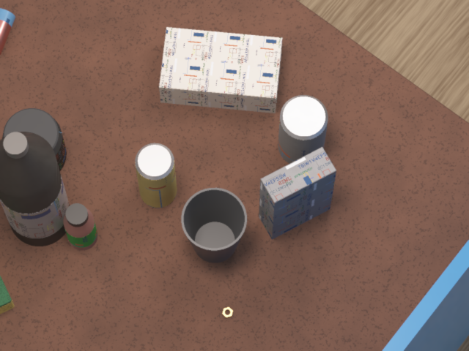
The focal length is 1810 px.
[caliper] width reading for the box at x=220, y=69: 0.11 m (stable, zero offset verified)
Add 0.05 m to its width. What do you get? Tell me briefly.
That would be 0.16 m.
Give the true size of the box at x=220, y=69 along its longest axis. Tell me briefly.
0.17 m end to end.
